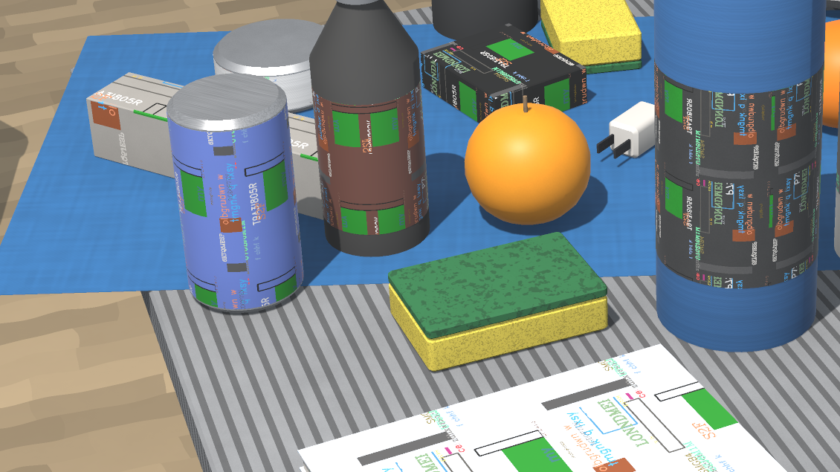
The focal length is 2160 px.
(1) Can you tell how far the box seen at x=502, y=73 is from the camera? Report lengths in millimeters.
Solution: about 1412 mm
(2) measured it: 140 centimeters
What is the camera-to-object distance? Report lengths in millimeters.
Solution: 1400 mm
